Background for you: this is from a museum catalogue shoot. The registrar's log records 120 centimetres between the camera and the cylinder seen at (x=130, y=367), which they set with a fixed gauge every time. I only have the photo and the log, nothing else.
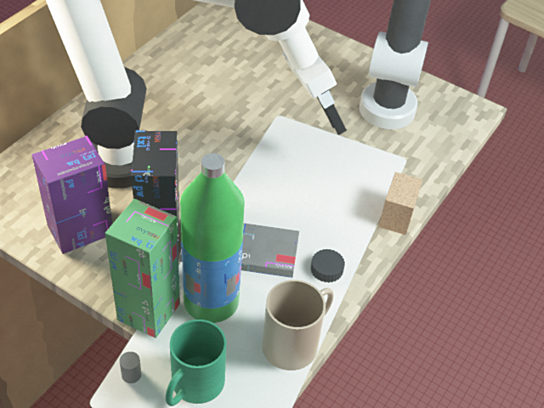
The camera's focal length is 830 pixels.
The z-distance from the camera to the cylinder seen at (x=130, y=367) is 120 centimetres.
